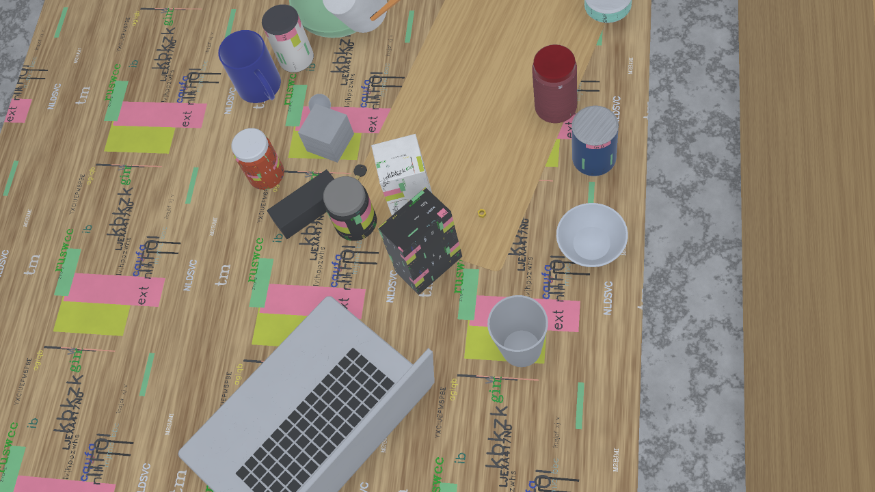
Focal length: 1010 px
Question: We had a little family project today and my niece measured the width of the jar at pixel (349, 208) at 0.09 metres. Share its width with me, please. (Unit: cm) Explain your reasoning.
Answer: True size = 9.0 cm, as given
No estimate is needed, so the answer is 9.0 cm.
